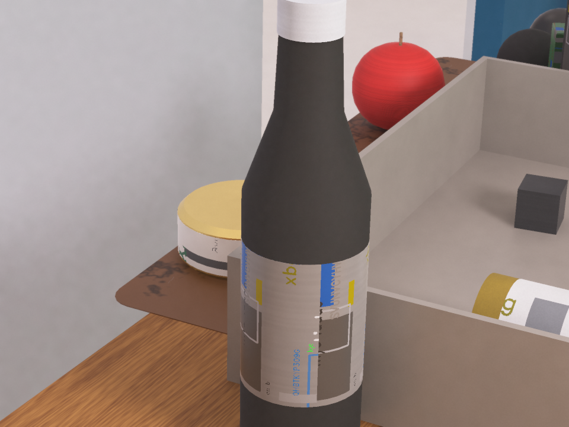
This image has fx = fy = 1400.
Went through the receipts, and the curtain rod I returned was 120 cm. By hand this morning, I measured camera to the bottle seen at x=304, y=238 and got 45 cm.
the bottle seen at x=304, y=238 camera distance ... 45 cm
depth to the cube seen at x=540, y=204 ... 66.3 cm
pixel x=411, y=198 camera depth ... 68.2 cm
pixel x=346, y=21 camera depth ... 269.2 cm
